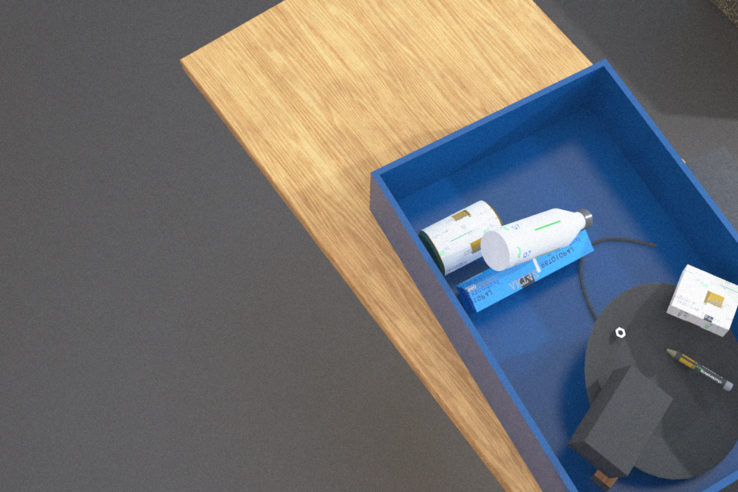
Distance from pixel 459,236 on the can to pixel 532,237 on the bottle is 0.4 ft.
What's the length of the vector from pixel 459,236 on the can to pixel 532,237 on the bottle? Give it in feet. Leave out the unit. 0.4
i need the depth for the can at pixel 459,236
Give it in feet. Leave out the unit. 5.1
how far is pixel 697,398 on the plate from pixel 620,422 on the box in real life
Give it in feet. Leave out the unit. 0.7
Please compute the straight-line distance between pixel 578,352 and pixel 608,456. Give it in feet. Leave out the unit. 0.7
